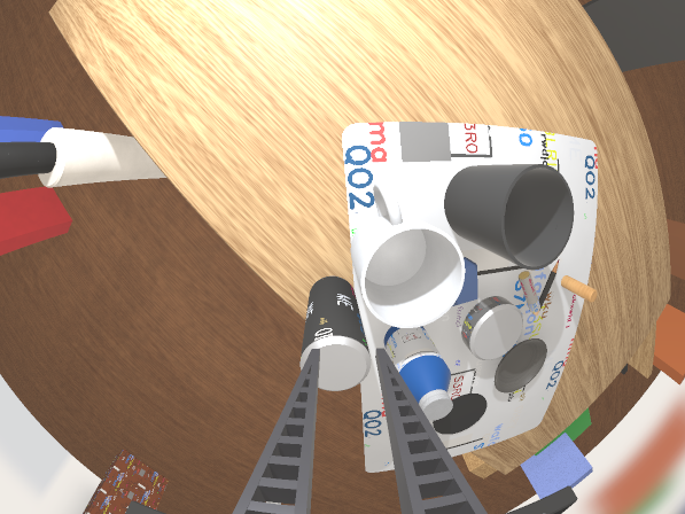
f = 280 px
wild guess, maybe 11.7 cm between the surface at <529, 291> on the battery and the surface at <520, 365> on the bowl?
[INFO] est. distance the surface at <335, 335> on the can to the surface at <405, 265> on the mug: 15.1 cm
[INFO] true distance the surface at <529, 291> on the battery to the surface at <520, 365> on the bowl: 14.6 cm
